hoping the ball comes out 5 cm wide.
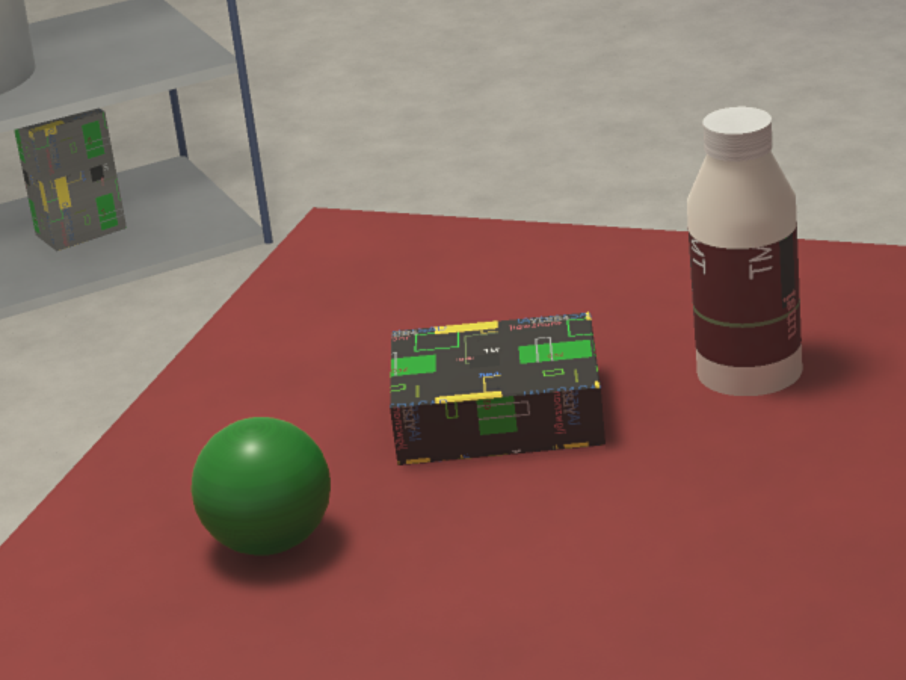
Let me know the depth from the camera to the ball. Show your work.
True size ≈ 5.4 cm
Edges: (200, 516), (321, 455)
Apparent size = √((321 − 200)² + (516 − 455)²) = 136 px
Focal length ≈ 2370 px
Depth = focal length × true size / apparent size = 2370 × 5.4 / 136 = 94.1 cm
